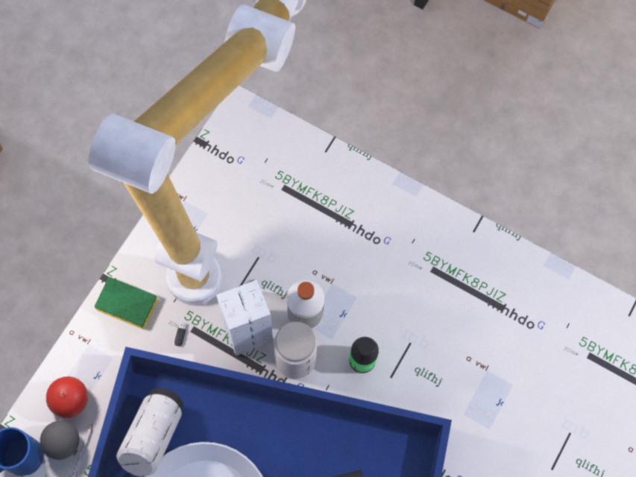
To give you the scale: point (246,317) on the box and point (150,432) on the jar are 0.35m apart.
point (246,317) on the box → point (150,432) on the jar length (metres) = 0.35
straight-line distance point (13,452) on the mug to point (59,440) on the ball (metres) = 0.16
